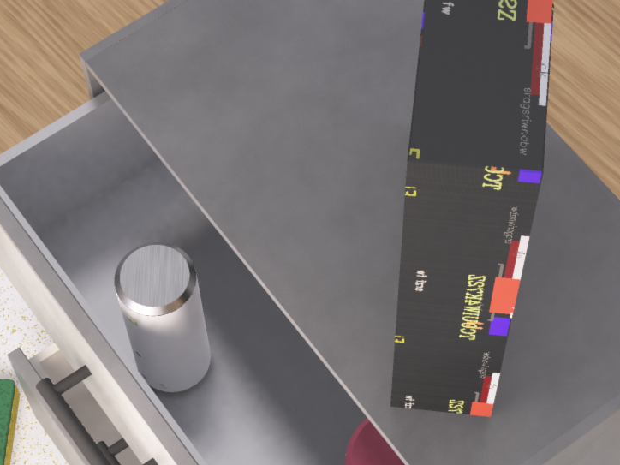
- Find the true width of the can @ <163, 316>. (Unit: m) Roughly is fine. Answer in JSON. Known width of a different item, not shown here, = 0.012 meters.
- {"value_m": 0.05}
